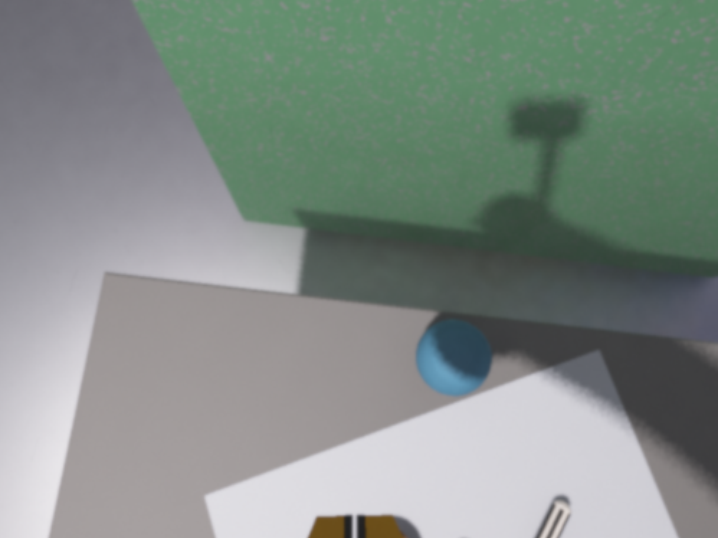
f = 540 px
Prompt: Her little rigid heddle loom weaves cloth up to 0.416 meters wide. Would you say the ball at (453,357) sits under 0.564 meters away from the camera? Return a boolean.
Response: true

